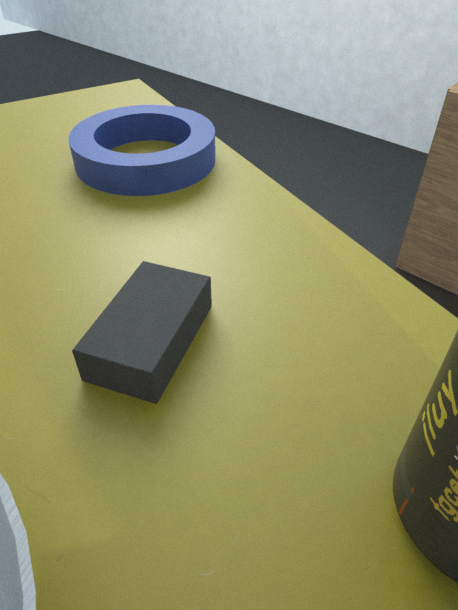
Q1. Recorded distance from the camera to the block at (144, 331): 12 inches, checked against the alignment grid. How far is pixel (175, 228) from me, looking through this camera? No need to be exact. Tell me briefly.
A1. 17 inches.

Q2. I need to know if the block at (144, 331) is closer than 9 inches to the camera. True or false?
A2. False

